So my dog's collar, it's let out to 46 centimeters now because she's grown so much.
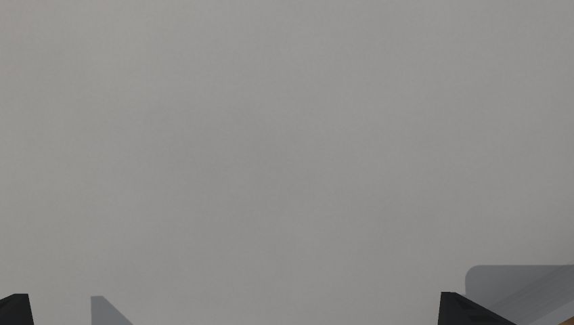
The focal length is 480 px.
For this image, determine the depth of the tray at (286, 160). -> It's roughly 13.5 centimeters from the lens.
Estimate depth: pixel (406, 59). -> Looks like 12.7 centimeters.
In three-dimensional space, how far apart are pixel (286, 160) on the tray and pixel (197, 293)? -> I'd say 5.1 centimeters.
